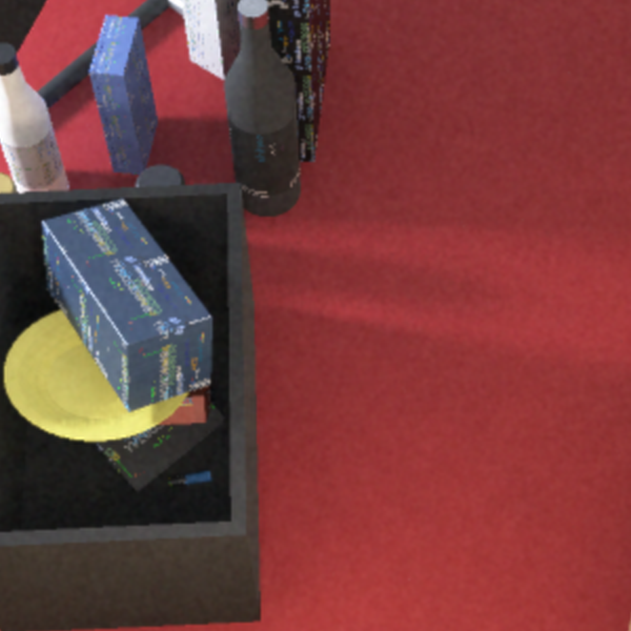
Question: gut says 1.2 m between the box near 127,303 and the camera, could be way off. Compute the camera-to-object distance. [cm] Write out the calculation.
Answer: Real size: about 20.9 cm
Opposite edges: (70, 214), (187, 390)
Apparent size = sqrt((187 - 70)^2 + (390 - 214)^2) = 211 px
Focal length: about 1400 px
Distance = focal length * real size / apparent size = 1400 * 20.9 / 211 = 138.7 cm
